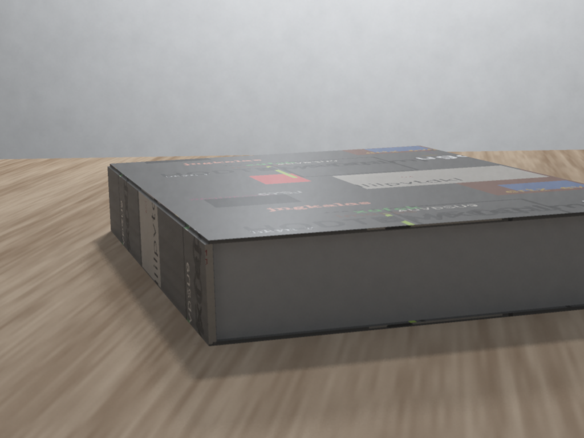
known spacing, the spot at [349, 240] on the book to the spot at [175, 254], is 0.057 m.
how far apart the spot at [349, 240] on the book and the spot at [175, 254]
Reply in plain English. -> From what you told me, 0.057 m.
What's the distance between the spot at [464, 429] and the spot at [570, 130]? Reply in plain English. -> It comes to 2.61 m.
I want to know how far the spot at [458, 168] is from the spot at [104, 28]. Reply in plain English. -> 2.607 m
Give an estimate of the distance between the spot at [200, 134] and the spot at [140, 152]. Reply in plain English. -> I get 0.16 m.
